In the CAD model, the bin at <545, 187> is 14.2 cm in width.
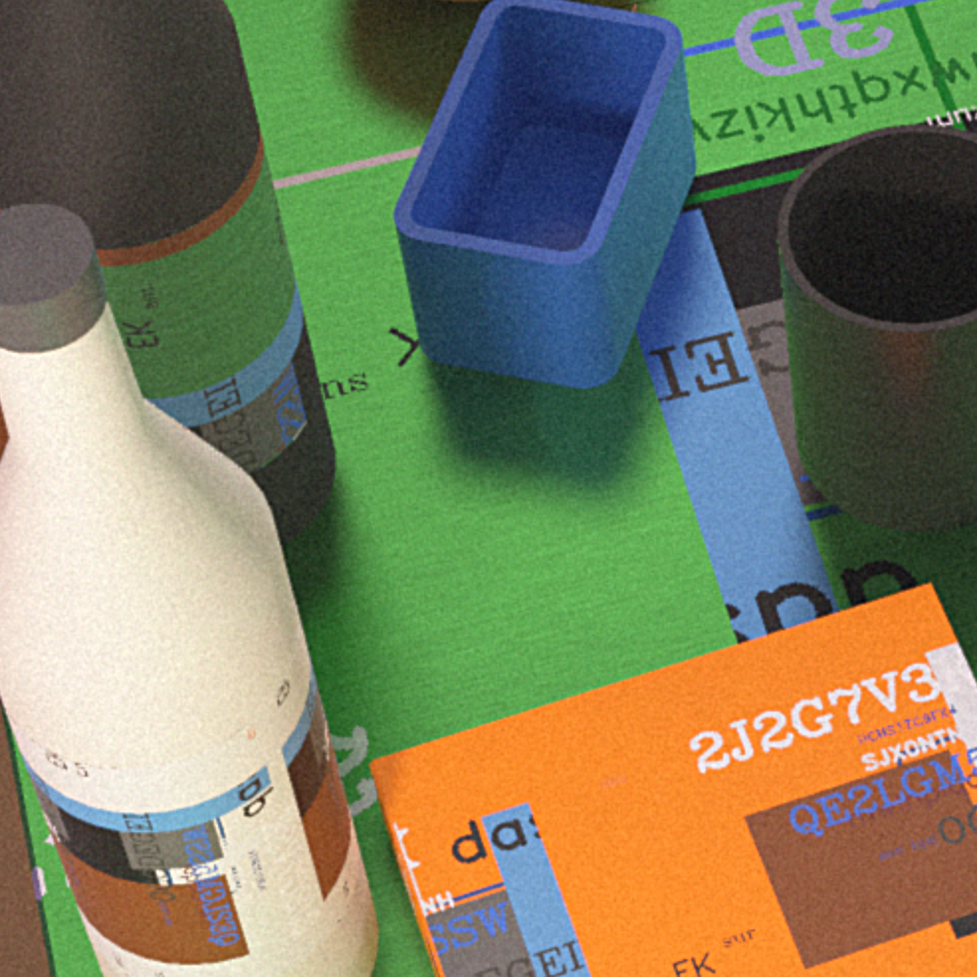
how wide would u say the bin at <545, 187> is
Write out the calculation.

Actual size = 14.2 cm (given)
So the width is 14.2 cm.
